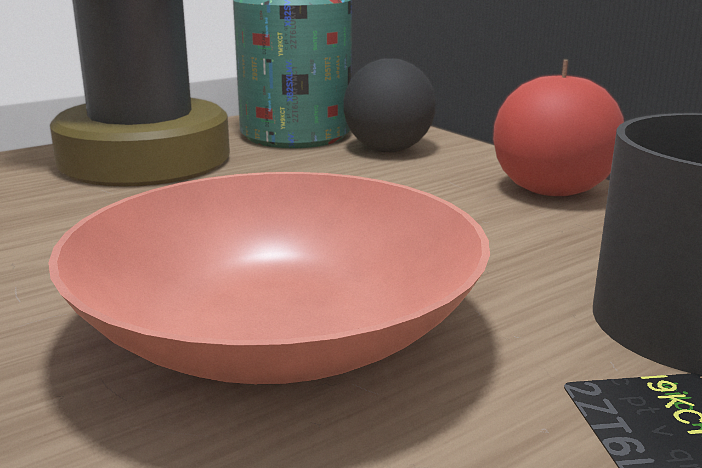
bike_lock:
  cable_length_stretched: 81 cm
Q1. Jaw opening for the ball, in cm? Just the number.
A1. 6.4

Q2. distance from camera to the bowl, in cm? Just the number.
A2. 35.8

